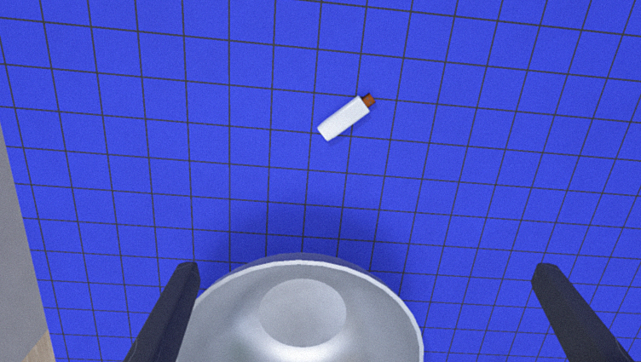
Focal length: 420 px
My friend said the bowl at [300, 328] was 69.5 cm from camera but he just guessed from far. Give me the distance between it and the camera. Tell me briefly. Looks like 35.6 cm.
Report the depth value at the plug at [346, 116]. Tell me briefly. Looks like 27.8 cm.
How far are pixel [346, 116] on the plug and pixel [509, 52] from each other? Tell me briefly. Around 11.4 cm, point to point.
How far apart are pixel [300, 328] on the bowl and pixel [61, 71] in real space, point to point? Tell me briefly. ~26 cm
